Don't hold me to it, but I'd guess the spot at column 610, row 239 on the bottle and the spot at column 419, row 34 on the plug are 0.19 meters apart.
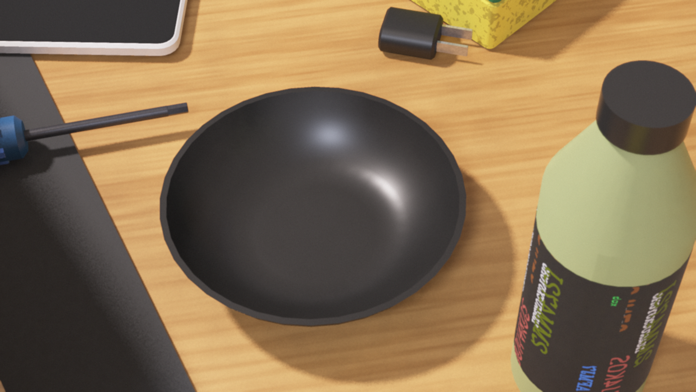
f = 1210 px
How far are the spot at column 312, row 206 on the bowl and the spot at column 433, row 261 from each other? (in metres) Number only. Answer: 0.073
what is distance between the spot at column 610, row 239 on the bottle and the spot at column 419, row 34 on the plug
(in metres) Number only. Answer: 0.243
